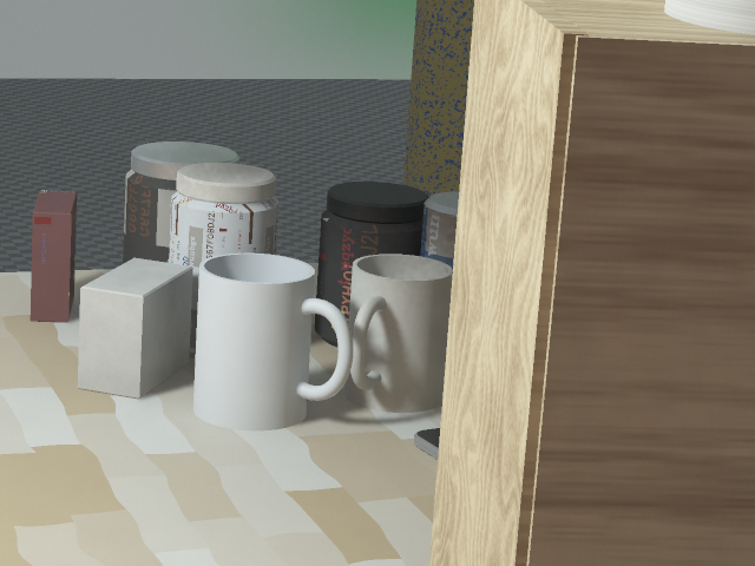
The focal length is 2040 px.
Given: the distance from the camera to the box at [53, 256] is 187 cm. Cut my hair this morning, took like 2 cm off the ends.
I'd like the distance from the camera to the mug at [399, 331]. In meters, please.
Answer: Approx. 1.69m.
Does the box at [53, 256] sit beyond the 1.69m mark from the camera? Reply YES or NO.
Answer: YES.
